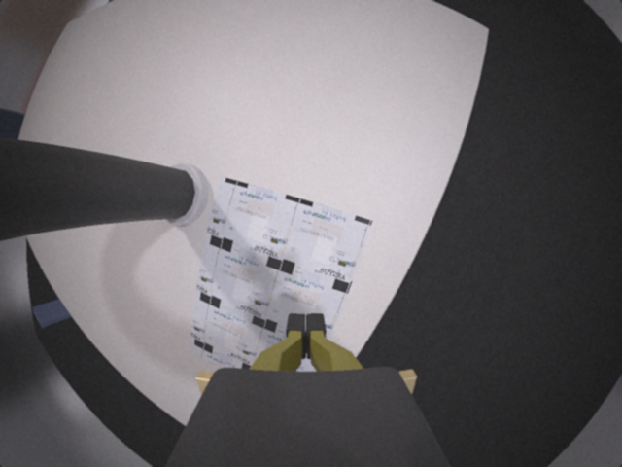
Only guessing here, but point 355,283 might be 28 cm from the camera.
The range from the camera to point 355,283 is 29.2 cm.
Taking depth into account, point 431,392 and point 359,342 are 143.1 cm apart.
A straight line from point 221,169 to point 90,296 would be 47.3 cm long.
